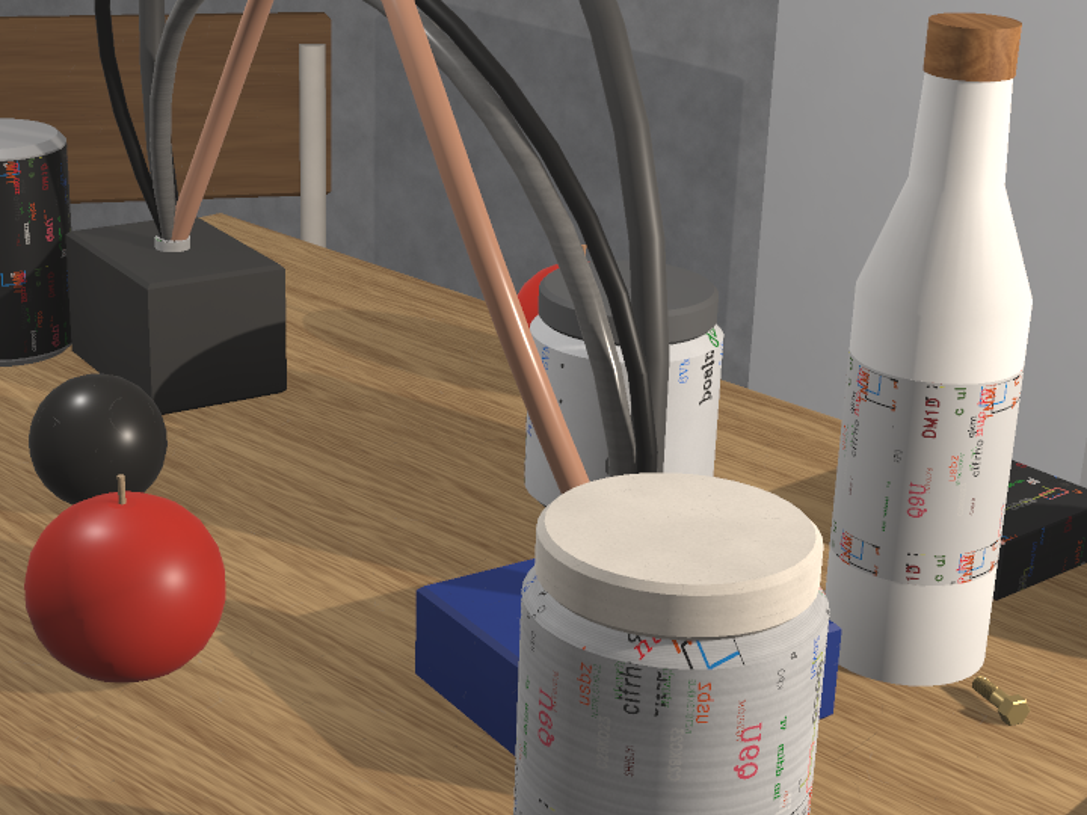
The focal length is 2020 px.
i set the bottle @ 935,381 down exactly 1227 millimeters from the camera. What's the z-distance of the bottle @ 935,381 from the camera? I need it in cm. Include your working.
Distance ~ 122.7 cm (from the question)
So the depth is 122.7 cm.
